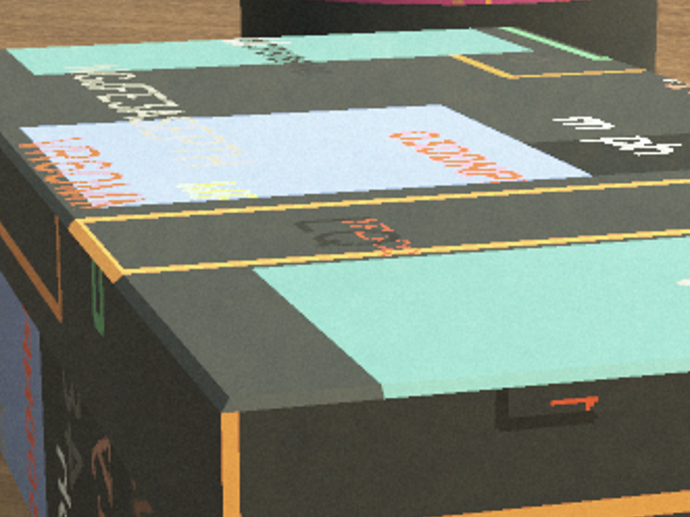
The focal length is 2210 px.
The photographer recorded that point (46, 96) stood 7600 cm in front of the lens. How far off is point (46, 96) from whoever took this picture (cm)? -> It looks closer to 27.3 cm, so I'd double-check that 7600 cm.
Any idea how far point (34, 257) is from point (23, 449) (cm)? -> about 2.8 cm
